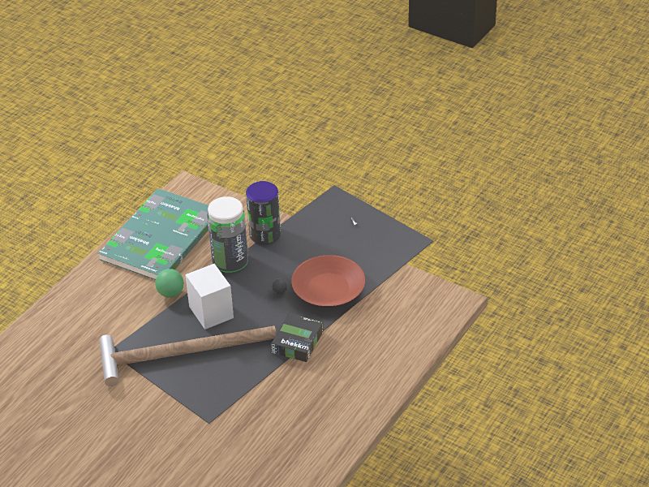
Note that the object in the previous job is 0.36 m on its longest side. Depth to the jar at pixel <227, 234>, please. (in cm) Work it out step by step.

Physical size ≈ 15.7 cm
Edges: (224, 196), (230, 272)
Size in the image = √((230 − 224)² + (272 − 196)²) = 76 px
Focal length ≈ 1410 px
Distance = focal length × physical size ÷ size in the image = 1410 × 15.7 ÷ 76 = 291.3 cm
